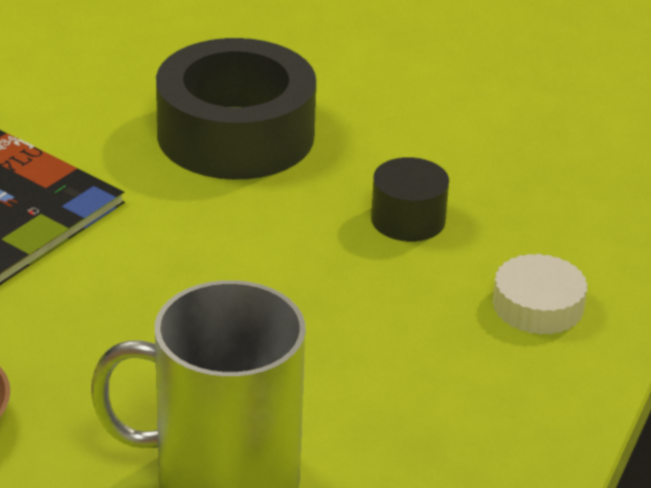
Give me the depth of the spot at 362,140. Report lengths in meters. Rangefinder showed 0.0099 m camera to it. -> 0.0099 m can't be right. It looks like about 1.359 m.
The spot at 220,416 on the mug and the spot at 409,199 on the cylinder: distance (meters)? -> 0.3 m
